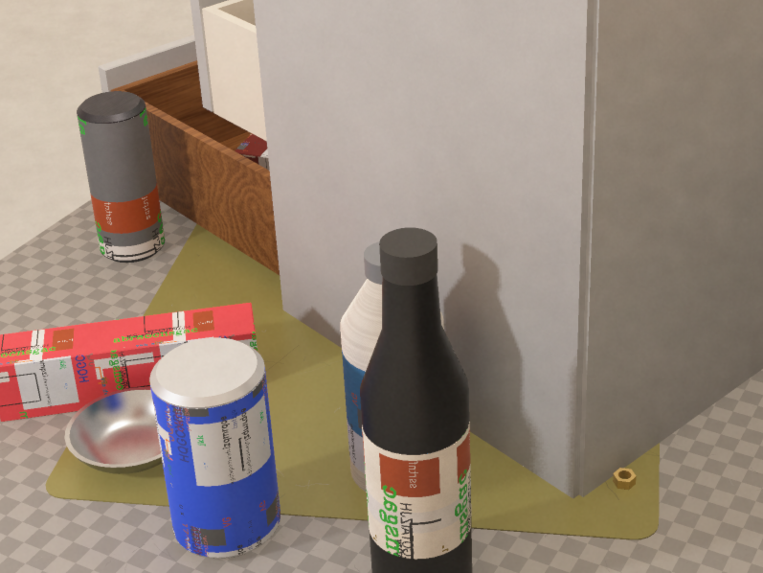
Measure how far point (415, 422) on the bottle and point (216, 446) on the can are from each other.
132 millimeters.
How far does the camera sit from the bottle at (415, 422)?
737 millimeters.
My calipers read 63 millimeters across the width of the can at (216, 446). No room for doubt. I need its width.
63 millimeters.
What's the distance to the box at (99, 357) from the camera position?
942 millimeters.
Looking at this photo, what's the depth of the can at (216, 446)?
788 millimeters.
